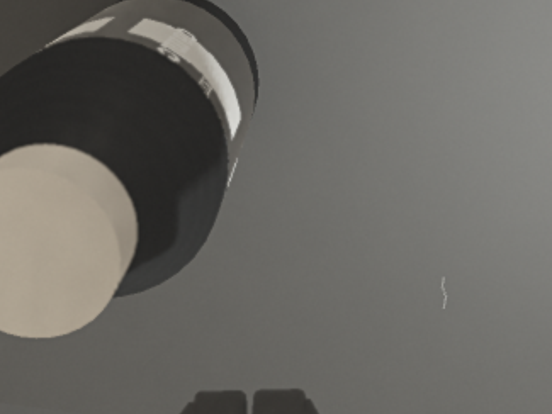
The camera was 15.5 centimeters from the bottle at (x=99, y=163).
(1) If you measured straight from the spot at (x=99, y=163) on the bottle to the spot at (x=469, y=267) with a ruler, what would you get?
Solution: 15 centimeters
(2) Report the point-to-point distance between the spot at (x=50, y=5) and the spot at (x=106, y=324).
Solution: 9.7 centimeters
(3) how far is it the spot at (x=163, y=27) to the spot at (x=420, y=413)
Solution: 15.3 centimeters
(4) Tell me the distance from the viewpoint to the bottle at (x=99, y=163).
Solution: 15.5 centimeters
